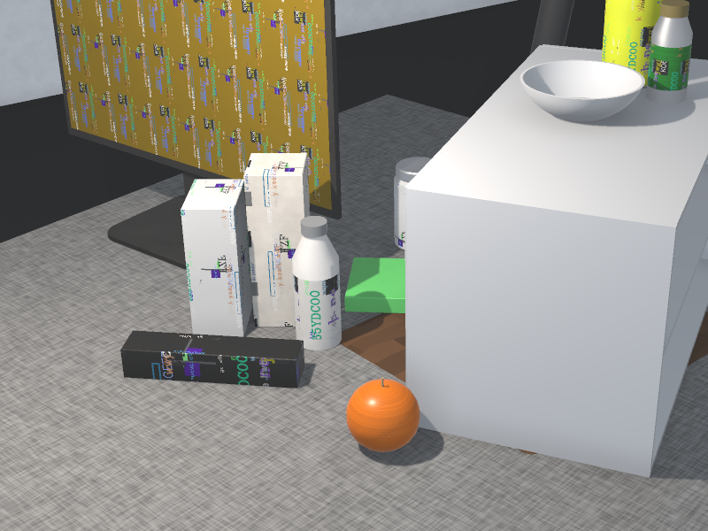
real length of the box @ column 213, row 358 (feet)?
I make the box @ column 213, row 358 about 0.7 ft.
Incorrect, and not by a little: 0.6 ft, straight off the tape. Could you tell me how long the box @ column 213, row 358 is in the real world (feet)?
From what you told me, 0.6 ft.
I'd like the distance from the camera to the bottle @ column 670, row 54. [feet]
It's 3.9 ft away.
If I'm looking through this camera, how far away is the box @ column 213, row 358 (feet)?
It's 3.9 ft away.
